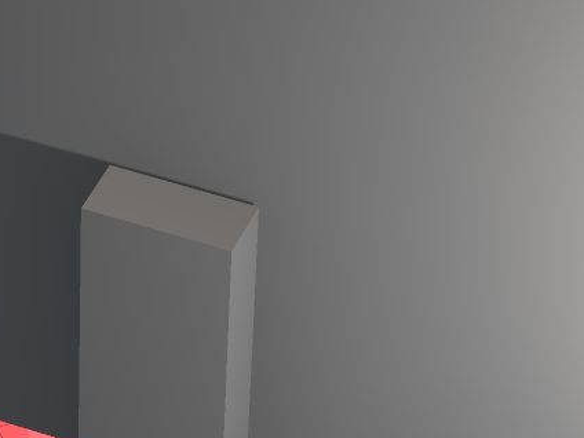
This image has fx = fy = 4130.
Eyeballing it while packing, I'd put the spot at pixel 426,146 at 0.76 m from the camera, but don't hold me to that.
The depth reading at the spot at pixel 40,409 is 1.51 m.
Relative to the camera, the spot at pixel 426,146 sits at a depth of 1.36 m.
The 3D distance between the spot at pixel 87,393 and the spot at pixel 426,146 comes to 0.17 m.
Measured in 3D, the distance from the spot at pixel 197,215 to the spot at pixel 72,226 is 0.06 m.
